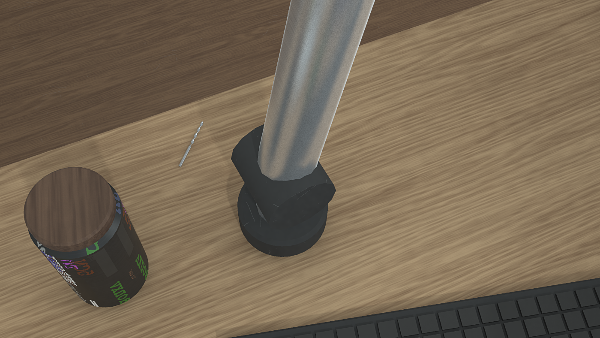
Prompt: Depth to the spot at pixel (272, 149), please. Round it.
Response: I'd say 54 centimetres.

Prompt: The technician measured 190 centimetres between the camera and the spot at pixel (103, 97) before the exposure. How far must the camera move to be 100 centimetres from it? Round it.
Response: It works out to 90 centimetres.

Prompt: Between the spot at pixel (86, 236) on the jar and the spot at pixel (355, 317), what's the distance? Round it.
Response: Straight line: 27 centimetres.

